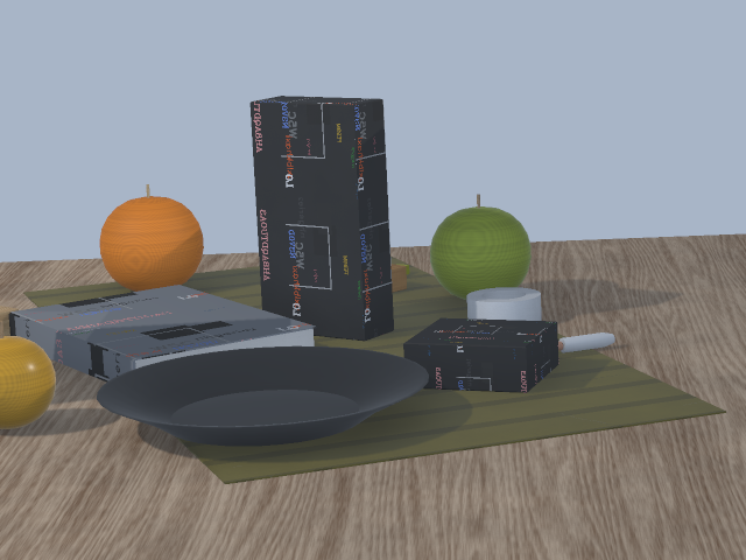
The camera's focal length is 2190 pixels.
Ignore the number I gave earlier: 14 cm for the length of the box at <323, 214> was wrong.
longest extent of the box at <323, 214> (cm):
17
